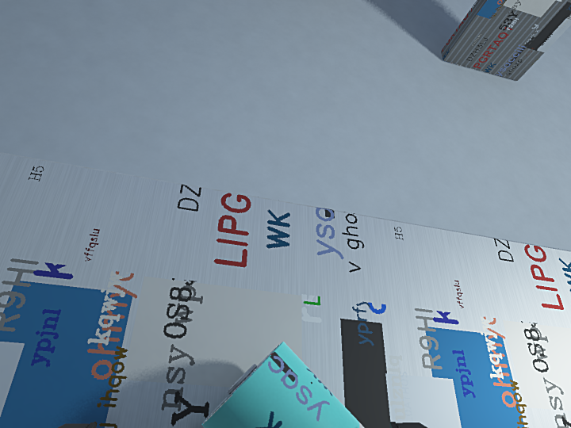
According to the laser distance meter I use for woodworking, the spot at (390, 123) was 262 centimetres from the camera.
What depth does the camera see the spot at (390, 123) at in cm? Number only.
262
